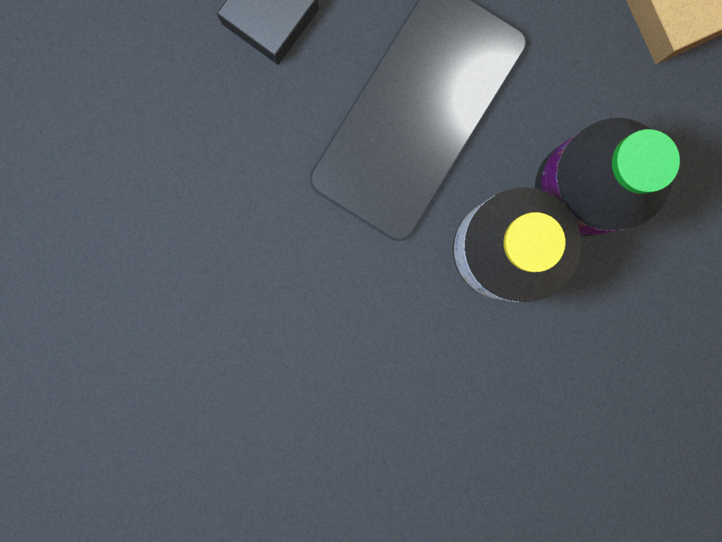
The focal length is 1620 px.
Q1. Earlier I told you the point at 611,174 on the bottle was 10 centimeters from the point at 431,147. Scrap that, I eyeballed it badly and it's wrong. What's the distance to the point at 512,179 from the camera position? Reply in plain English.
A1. I'd say 101 centimeters.

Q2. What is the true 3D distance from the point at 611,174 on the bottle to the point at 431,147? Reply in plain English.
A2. Looks like 21.5 centimeters.

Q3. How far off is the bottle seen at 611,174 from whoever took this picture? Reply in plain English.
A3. Maybe 80.4 centimeters.

